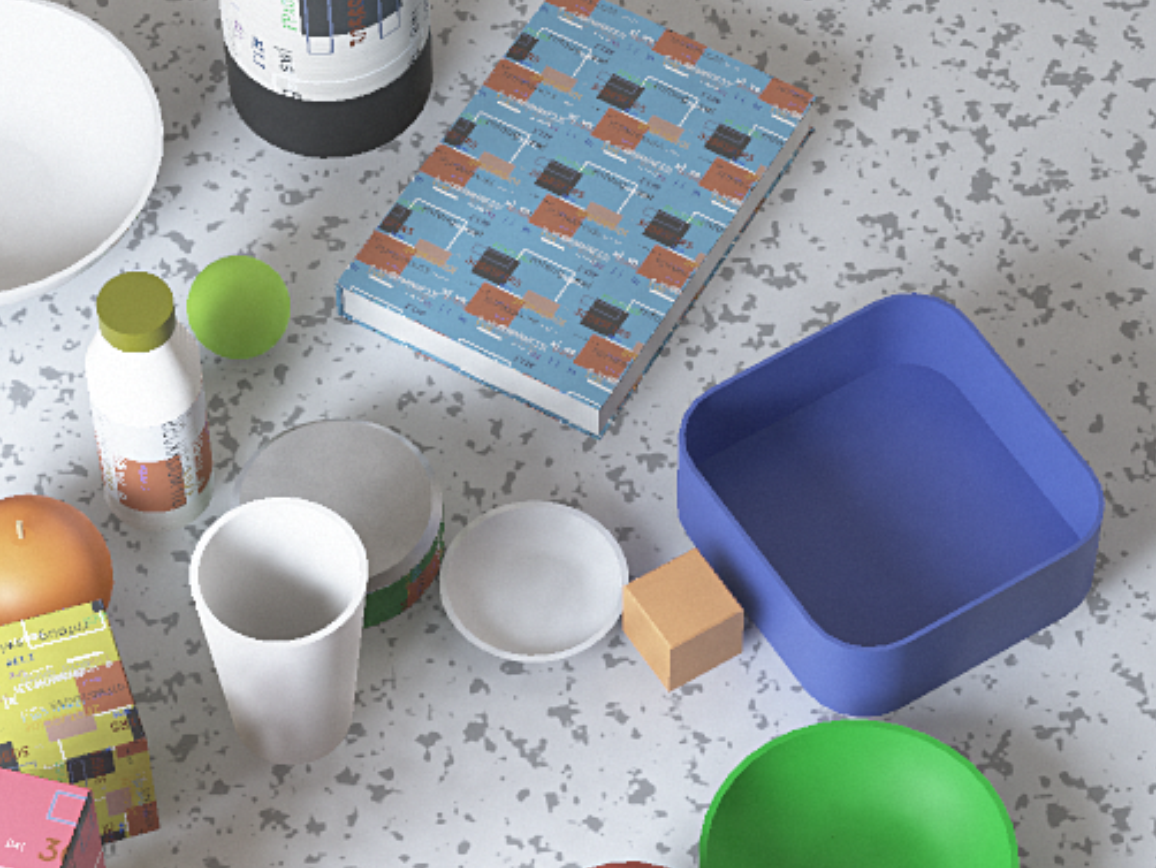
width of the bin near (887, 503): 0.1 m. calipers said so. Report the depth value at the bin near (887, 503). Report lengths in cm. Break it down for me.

Real span = 10.0 cm (as stated)
Edges: (744, 610), (1028, 395)
Span in the image = sqrt((1028 - 744)^2 + (610 - 395)^2) = 356 px
Focal length: about 5030 px
Distance from the camera = focal length * real span / span in the image = 5030 * 10.0 / 356 = 141.3 cm
